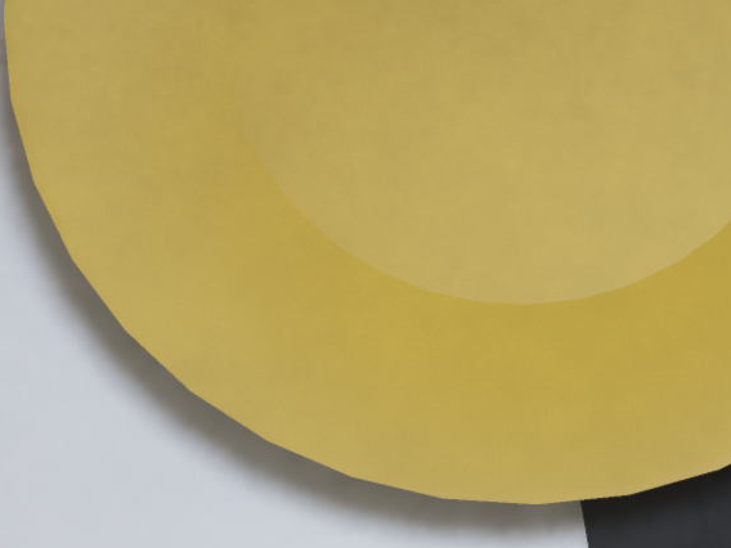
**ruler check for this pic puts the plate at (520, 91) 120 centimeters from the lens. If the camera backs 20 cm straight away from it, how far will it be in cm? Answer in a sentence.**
That comes to 140 cm.

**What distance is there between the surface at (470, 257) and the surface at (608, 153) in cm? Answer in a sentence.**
The Euclidean distance from the surface at (470, 257) to the surface at (608, 153) measures 5 cm.

